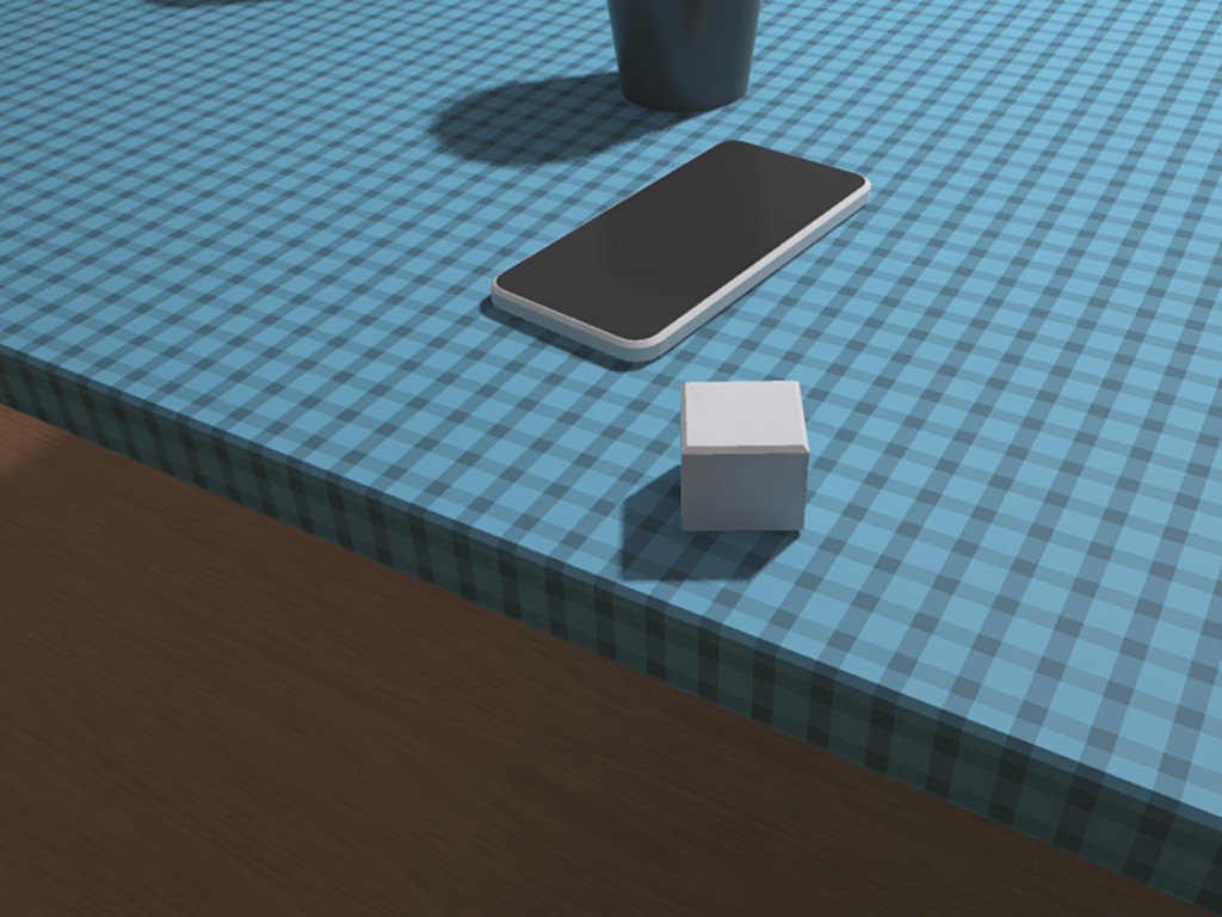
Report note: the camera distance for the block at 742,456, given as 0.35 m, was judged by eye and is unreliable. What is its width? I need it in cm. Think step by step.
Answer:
Distance: about 31.0 cm
Endpoints: (680, 456), (808, 456)
Size in pixels = 808 - 680 = 128 px
Focal length: about 1240 px
Physical size = distance * size in pixels / focal length = 31.0 * 128 / 1240 = 3.2 cm
